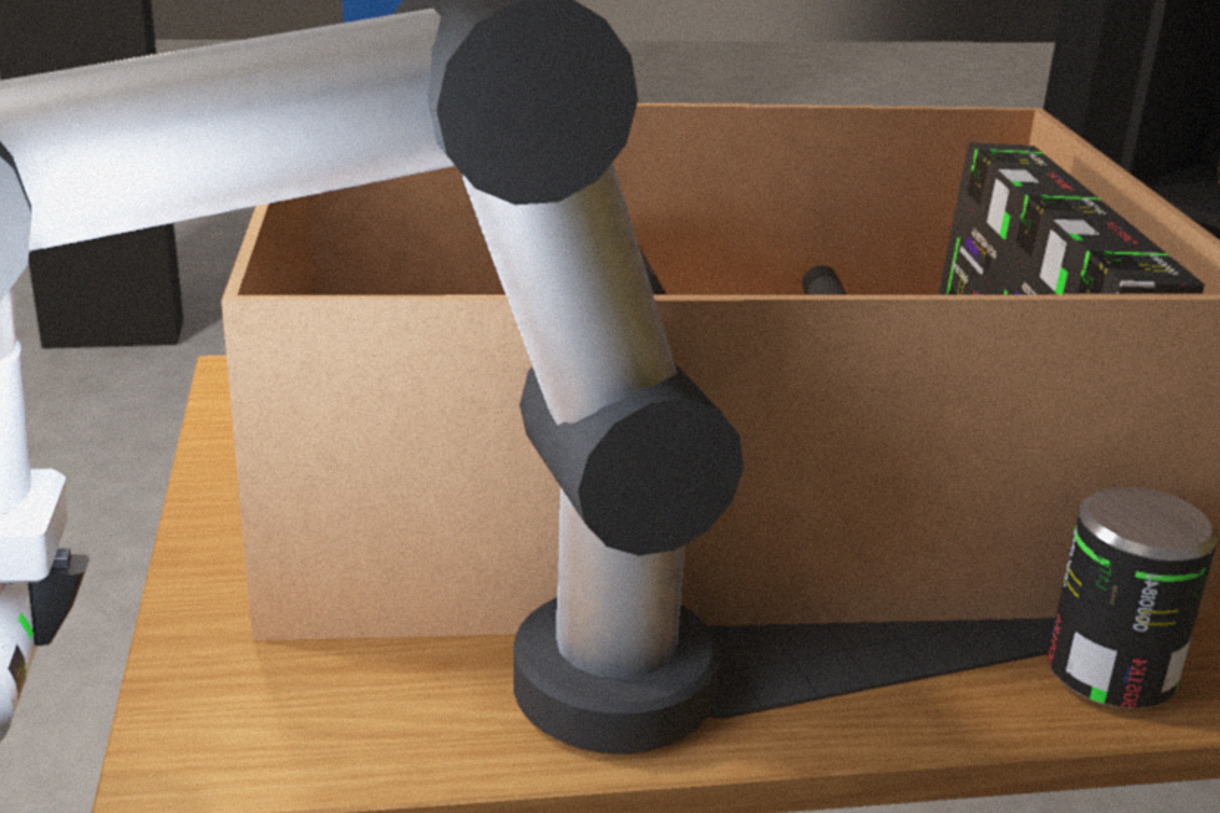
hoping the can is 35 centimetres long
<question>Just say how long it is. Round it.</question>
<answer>roughly 13 centimetres</answer>
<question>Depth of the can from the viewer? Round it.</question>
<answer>roughly 78 centimetres</answer>
